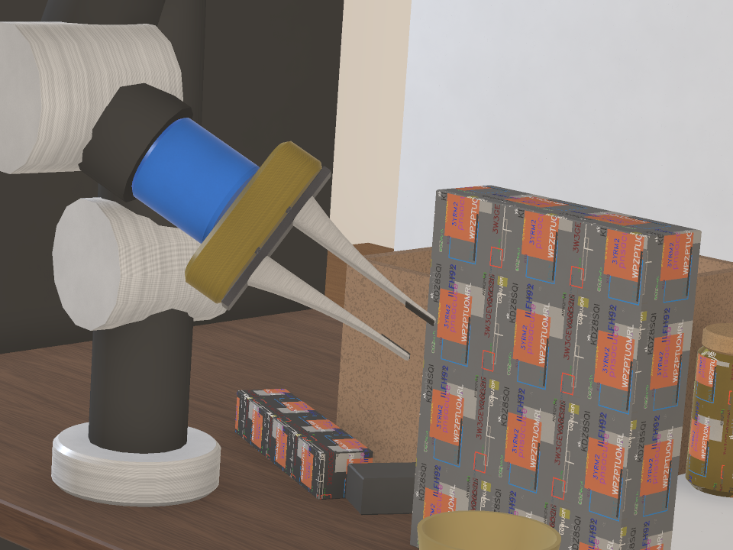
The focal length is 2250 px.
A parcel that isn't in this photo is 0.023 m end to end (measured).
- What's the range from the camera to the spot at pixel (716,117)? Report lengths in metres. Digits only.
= 2.23
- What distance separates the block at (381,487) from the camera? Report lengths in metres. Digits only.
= 1.72
